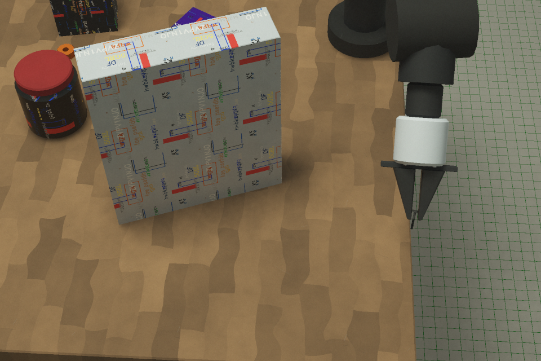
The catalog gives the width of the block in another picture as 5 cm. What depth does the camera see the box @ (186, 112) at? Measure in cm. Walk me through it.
Actual span ≈ 22.8 cm
Edges: (95, 136), (280, 90)
Span in the image = √((280 - 95)² + (136 - 90)²) = 191 px
Focal length ≈ 870 px
Depth = focal length × actual span / span in the image = 870 × 22.8 / 191 = 103.9 cm
